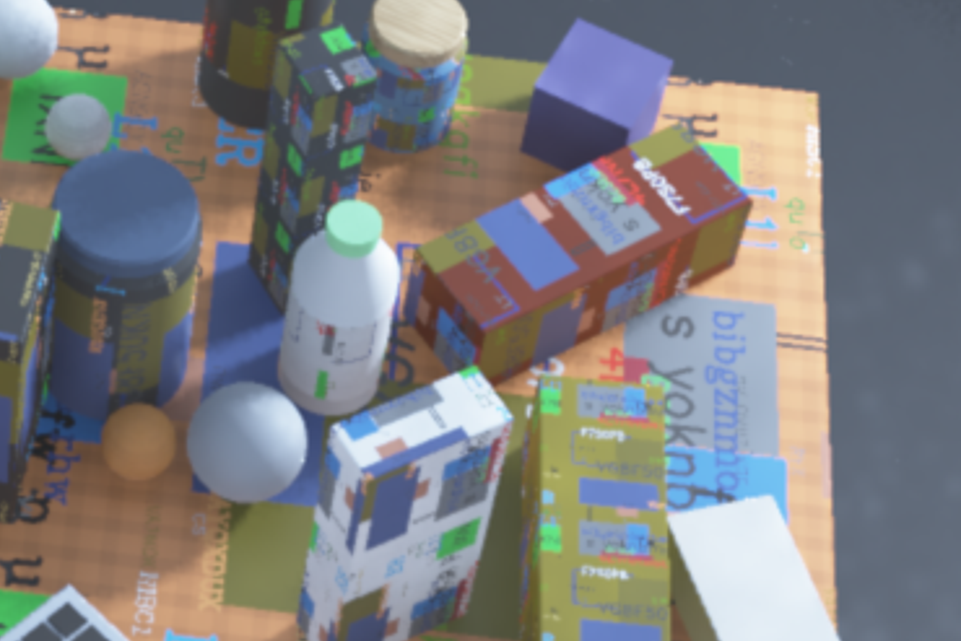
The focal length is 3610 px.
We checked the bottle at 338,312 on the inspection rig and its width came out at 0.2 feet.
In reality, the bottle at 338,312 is 0.2 feet wide.
